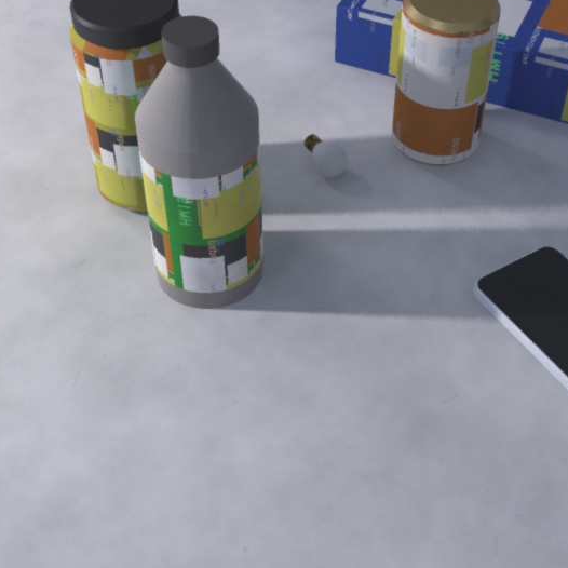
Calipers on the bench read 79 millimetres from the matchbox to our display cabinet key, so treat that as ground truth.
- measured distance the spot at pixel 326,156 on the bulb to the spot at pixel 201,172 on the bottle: 171 millimetres.
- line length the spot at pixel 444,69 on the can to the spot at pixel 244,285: 198 millimetres.
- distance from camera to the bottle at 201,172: 554 millimetres.
